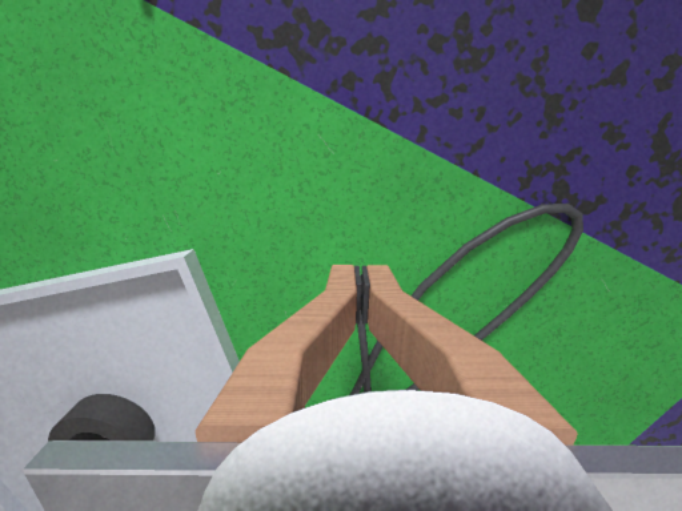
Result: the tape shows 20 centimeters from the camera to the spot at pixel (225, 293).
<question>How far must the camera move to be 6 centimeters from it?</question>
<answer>14 centimeters</answer>
